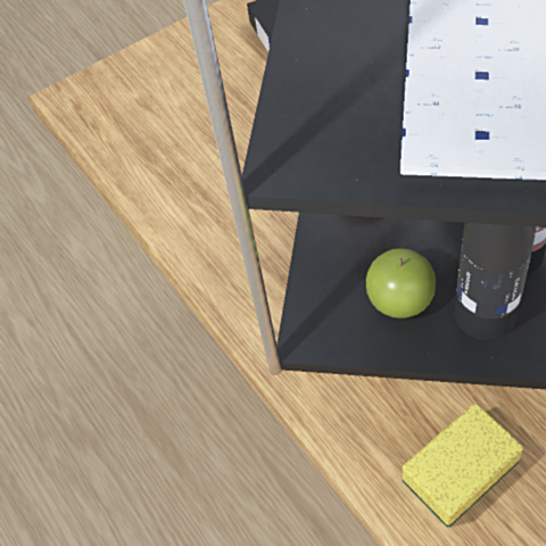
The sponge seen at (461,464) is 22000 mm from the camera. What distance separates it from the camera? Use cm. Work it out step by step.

22000 mm can't be right, so I'll go by the picture.
Actual size ≈ 6.2 cm
Opposite edges: (437, 436), (487, 490)
Size in pixels = √((487 − 437)² + (490 − 436)²) = 74 px
Focal length ≈ 920 px
Depth = focal length × actual size ÷ size in pixels = 920 × 6.2 ÷ 74 = 77.1 cm
